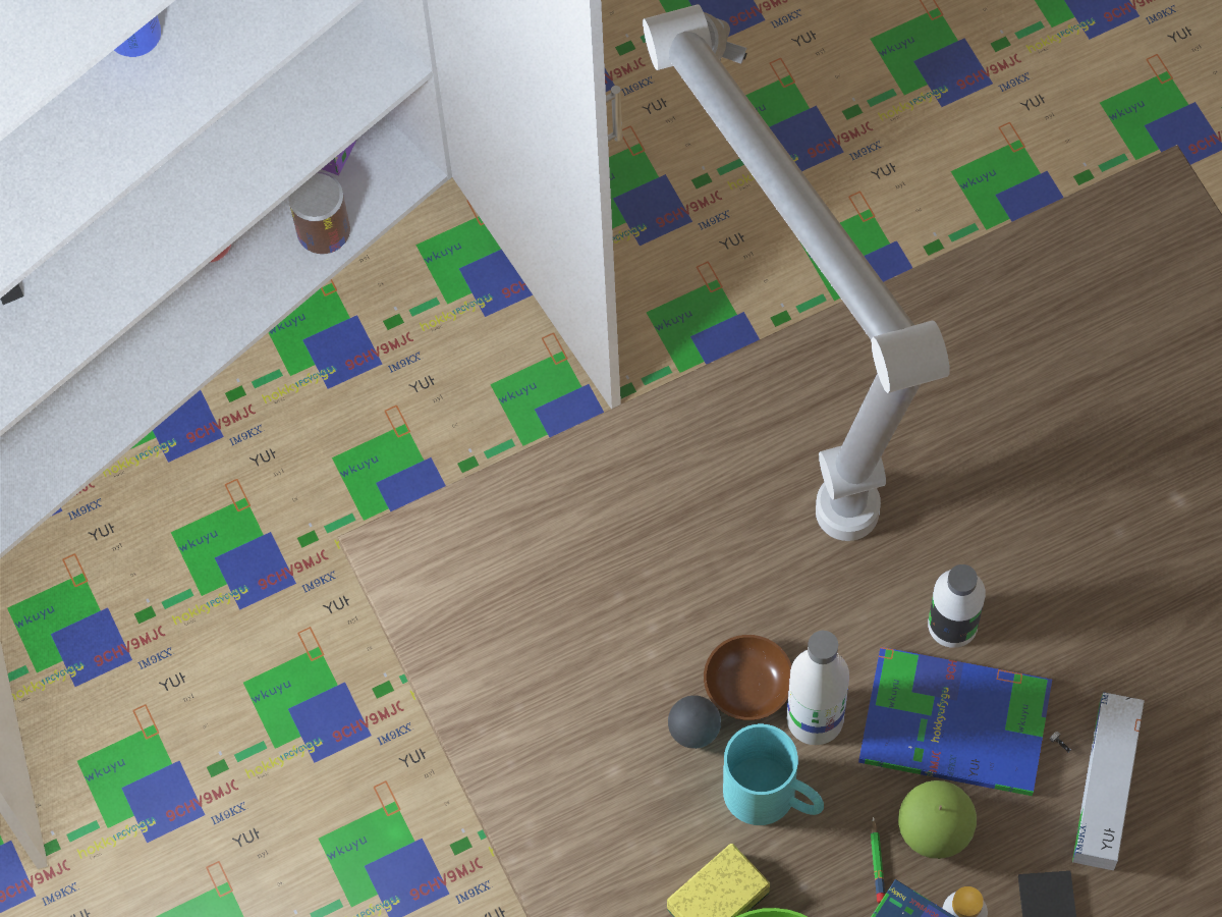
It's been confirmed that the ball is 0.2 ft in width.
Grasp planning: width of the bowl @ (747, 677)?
Edge to edge, the bowl @ (747, 677) spans 0.3 ft.
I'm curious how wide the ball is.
Width-wise, the ball comes in at 0.2 ft.
